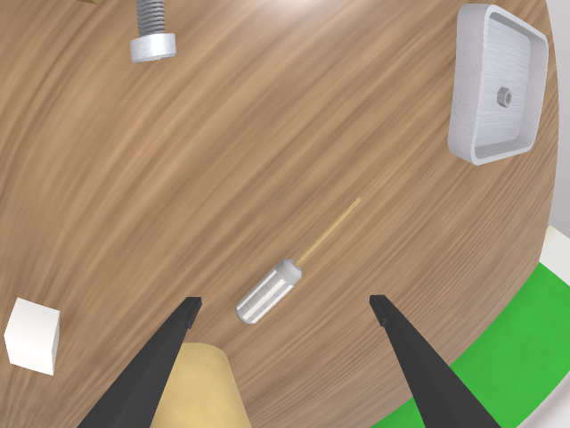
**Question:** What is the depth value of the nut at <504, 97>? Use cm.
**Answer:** I'd say 18.3cm.

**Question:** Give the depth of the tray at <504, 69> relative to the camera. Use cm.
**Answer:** Looks like 17.9cm.

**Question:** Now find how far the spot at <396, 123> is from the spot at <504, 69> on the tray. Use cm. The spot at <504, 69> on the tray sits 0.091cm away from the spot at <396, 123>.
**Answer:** It looks closer to 14.5cm, so I'd double-check that 0.091cm.

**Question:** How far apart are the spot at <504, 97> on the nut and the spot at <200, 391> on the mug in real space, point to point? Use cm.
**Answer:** The distance is about 33.4cm.

